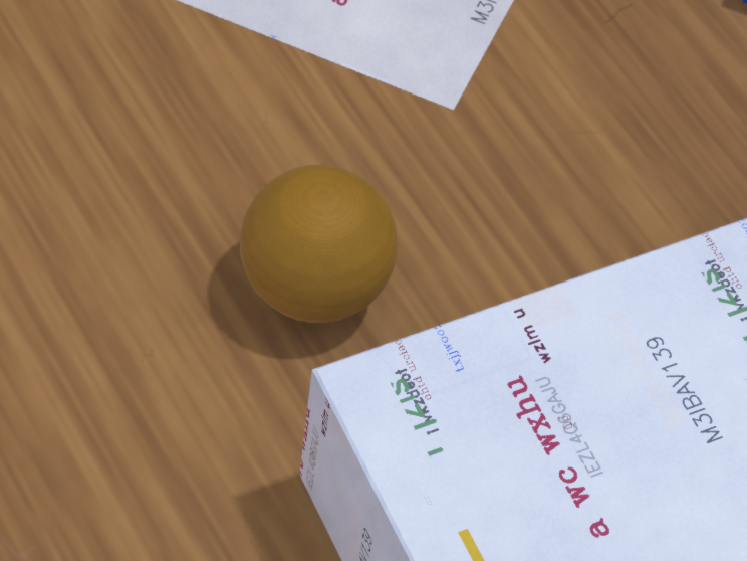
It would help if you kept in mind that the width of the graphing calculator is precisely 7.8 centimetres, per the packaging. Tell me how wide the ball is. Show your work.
Depth ≈ 59.0 cm
Edge pixels: (240, 243), (397, 243)
Span in the image = 397 - 240 = 157 px
Focal length ≈ 2210 px
True span = depth · span in the image / focal length = 59.0 · 157 / 2210 = 4.2 cm
